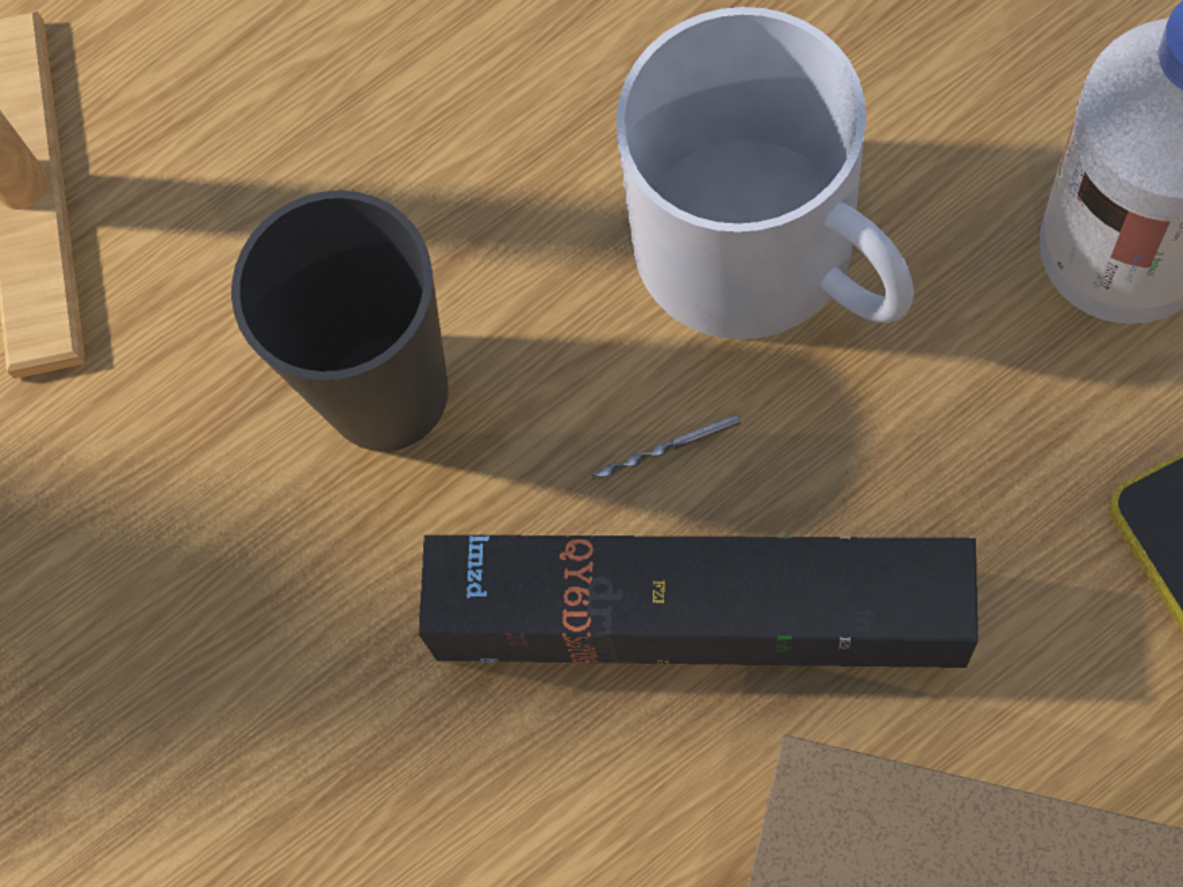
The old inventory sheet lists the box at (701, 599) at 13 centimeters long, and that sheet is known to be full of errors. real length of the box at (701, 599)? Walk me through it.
Distance ~ 71.9 cm
Edges: (421, 599), (976, 602)
Apparent size = sqrt((976 - 421)**2 + (602 - 599)**2) = 555 px
Focal length ~ 2030 px
Actual size = distance * apparent size / focal length = 71.9 * 555 / 2030 = 19.7 cm
